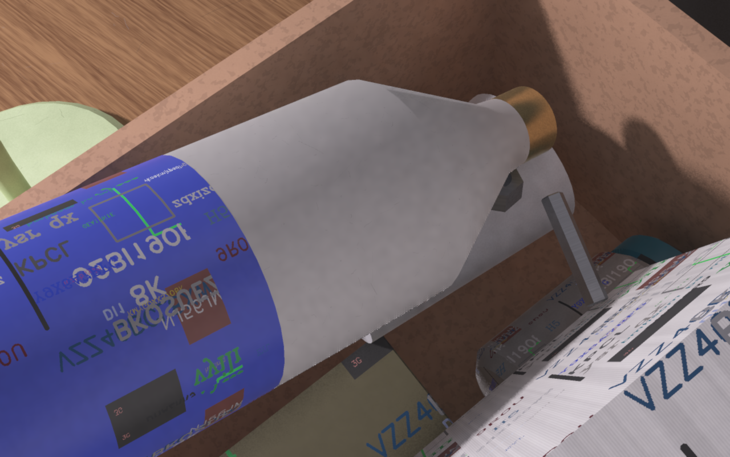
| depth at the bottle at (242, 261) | 11.1 inches. |
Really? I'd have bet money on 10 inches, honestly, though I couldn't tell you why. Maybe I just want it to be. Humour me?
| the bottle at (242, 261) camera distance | 11.1 inches. |
